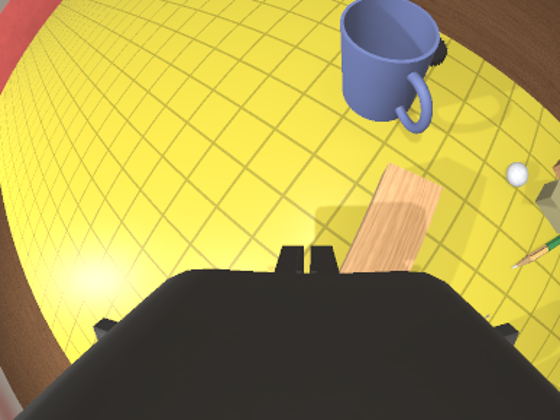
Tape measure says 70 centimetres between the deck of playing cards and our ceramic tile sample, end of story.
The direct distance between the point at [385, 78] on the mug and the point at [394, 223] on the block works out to 11.4 centimetres.
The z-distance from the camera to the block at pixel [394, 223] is 19.5 centimetres.
